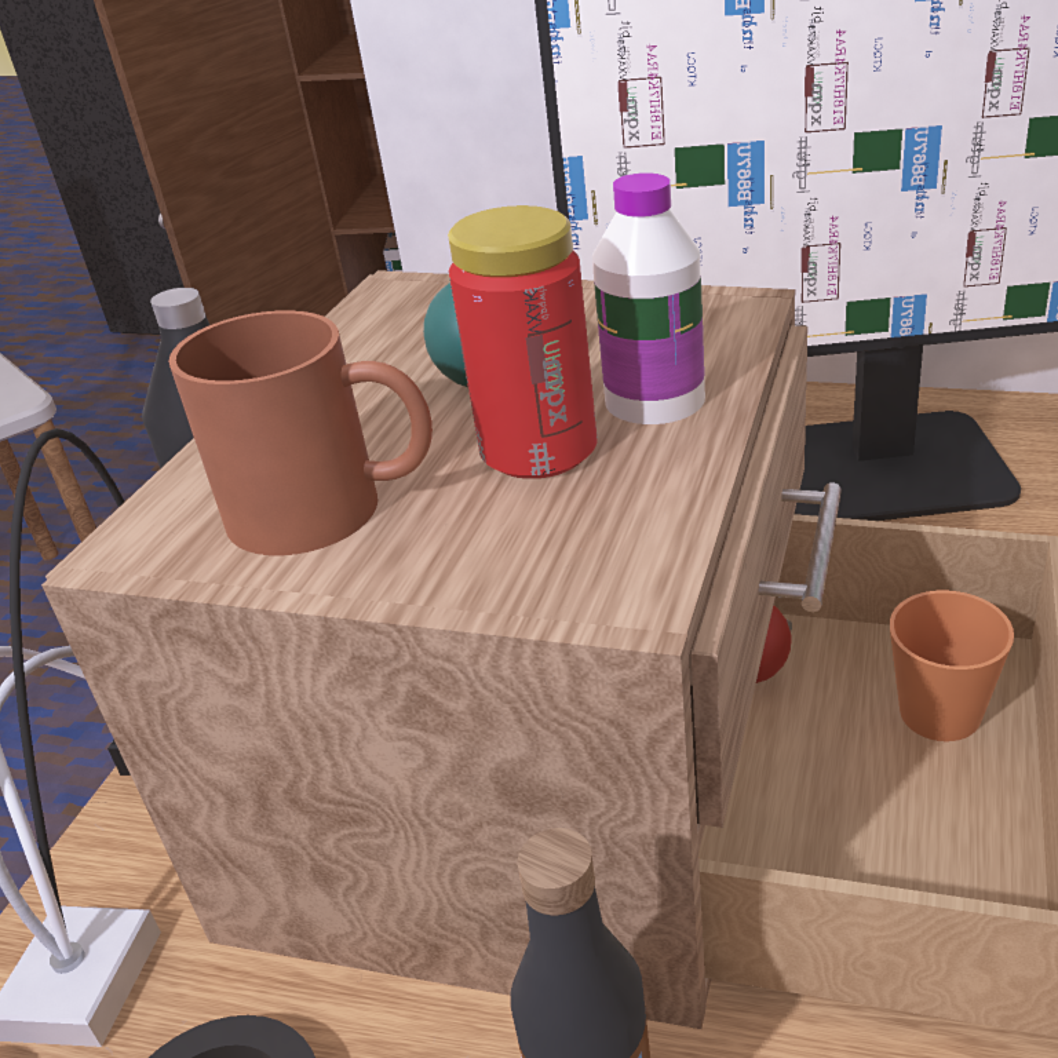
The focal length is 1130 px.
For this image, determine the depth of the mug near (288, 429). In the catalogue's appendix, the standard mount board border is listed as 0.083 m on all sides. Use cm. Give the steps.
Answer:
Actual size ≈ 10.4 cm
Endpoints: (201, 458), (416, 385)
Size in pixels = √((416 - 201)² + (458 - 385)²) = 227 px
Distance from the camera = focal length × actual size / size in pixels = 1130 × 10.4 / 227 = 51.8 cm
